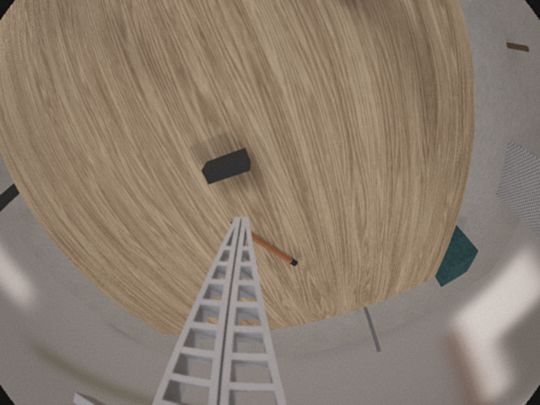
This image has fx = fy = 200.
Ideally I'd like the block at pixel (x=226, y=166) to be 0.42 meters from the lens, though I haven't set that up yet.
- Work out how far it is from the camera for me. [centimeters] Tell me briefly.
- 20 cm, roughly.
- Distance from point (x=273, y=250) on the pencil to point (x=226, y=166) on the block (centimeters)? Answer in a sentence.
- They're about 14.9 cm apart.
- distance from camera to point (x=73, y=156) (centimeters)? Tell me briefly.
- Depth: 19.6 cm.
